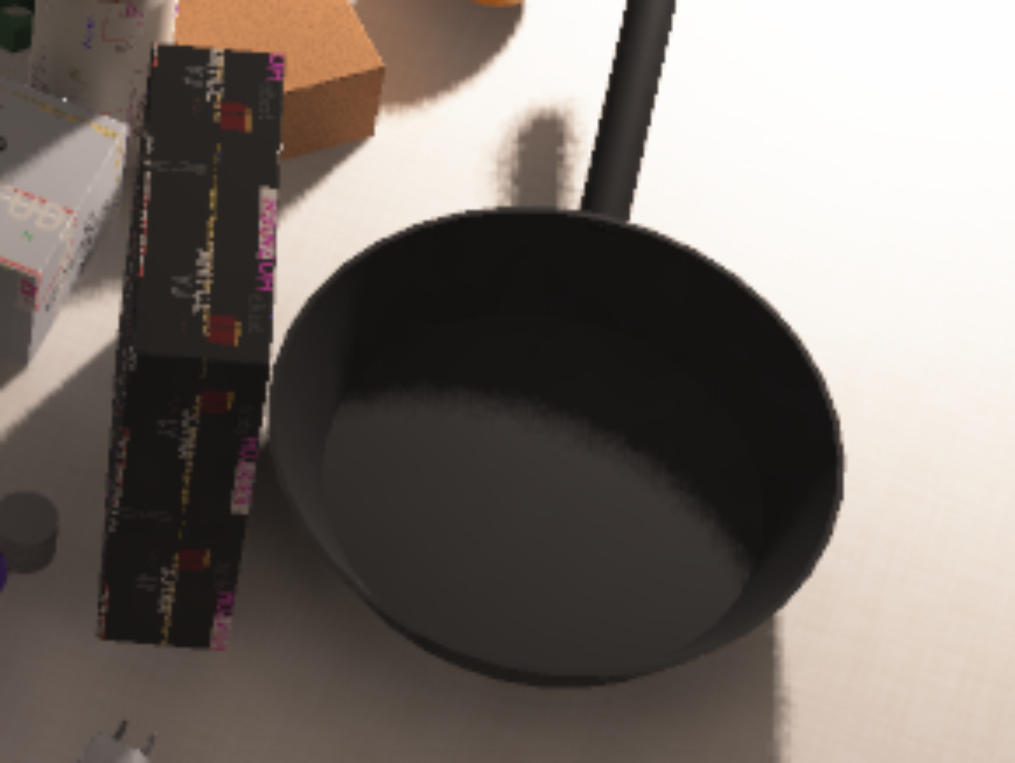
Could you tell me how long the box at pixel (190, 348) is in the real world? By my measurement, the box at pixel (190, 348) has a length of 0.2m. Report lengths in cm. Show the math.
Physical size = 20.0 cm (as stated)
There's nothing to calculate: the length is 20.0 cm.
